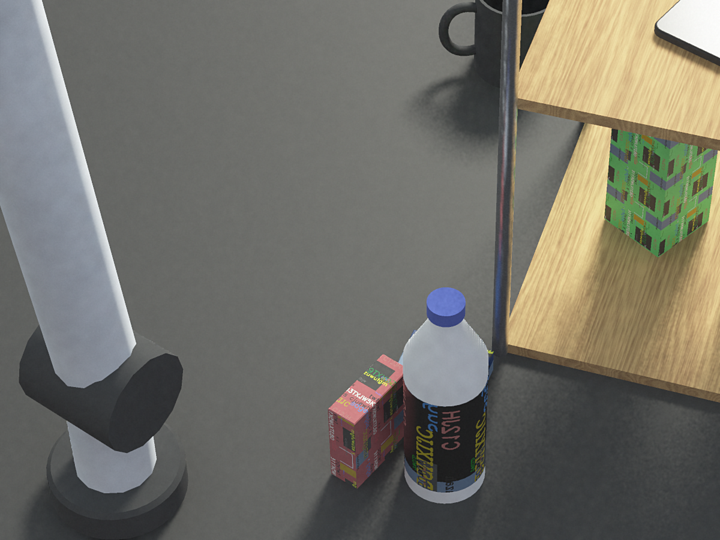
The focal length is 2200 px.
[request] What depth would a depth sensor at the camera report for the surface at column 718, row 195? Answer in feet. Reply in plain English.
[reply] It's 6.7 feet away.
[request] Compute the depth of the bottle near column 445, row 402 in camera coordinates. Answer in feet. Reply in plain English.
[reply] Approximately 5.7 feet.
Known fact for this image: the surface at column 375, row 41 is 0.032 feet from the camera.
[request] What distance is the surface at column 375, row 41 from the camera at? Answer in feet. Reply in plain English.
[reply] 0.032 feet can't be right. It looks like about 7.3 feet.
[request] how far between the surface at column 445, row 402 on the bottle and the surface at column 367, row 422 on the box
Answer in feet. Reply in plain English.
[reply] Around 0.3 feet, point to point.
